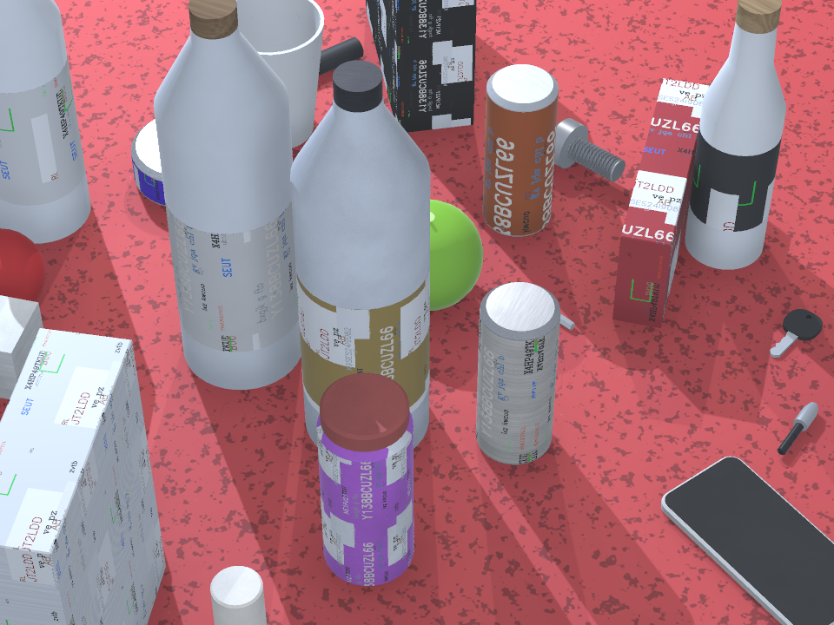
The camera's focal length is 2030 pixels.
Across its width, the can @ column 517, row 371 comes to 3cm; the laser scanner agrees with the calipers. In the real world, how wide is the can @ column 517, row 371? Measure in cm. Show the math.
Real size = 3.0 cm (given)
Answer: 3.0 cm
